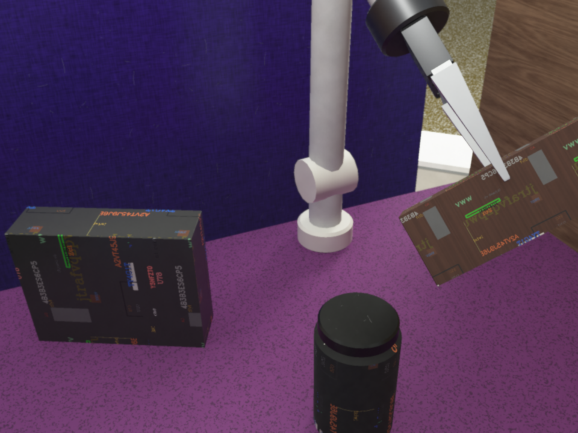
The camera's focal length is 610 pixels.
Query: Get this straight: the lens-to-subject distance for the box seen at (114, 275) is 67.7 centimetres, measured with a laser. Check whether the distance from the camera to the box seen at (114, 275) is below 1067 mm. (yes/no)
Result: Yes
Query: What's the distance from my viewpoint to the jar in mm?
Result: 535 mm
